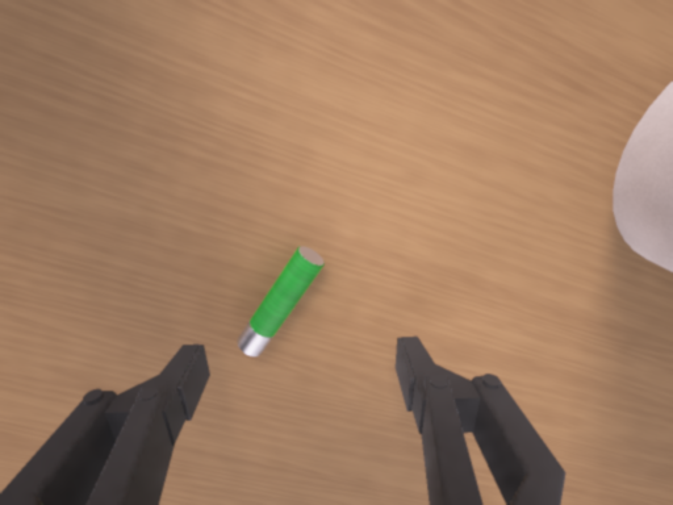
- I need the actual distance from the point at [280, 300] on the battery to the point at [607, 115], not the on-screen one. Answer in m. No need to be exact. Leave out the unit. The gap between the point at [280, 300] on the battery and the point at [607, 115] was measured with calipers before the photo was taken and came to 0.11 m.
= 0.11
